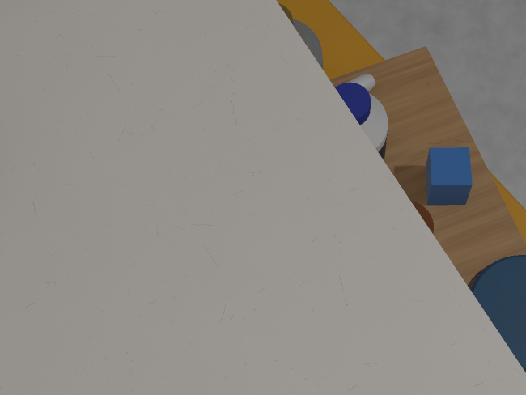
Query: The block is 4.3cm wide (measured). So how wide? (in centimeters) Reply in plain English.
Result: 4.3cm wide.
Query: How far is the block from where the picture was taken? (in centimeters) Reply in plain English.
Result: The camera is 86.4cm from the block.
